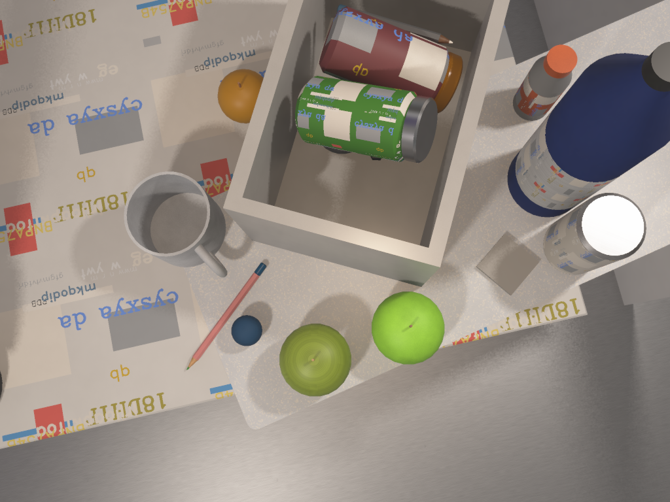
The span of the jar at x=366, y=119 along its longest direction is 13.1 cm.
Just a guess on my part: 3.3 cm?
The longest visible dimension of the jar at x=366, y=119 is 13.1 cm.
